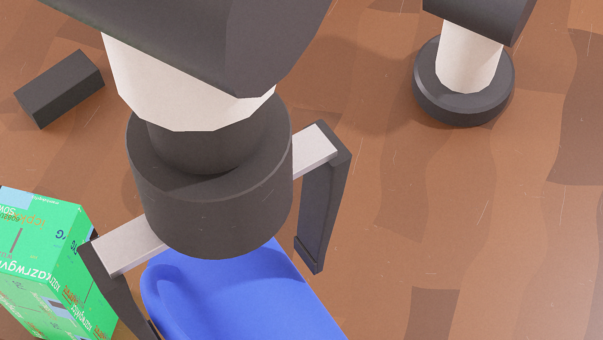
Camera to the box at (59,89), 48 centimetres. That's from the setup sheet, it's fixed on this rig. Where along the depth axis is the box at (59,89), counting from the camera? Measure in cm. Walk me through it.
Depth ≈ 48.0 cm (from the question)
Answer: 48.0 cm
